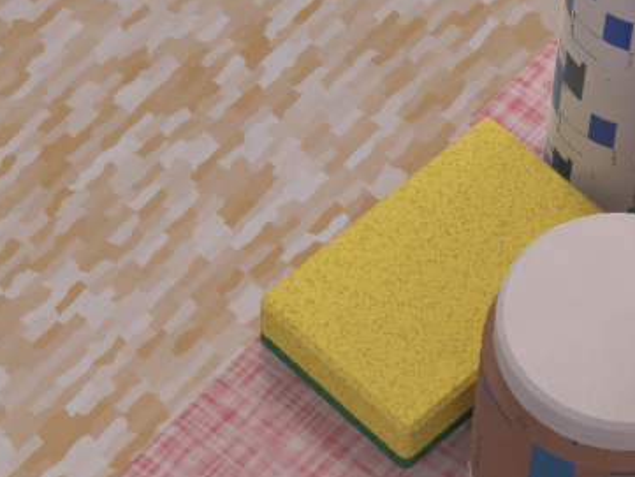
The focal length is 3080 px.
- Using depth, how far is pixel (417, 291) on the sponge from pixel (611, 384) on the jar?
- About 11.5 centimeters.
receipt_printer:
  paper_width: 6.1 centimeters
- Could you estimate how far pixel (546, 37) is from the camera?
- It's about 221.1 centimeters away.
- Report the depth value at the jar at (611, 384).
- Approximately 89.6 centimeters.
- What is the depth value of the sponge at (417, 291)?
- That's 99.5 centimeters.
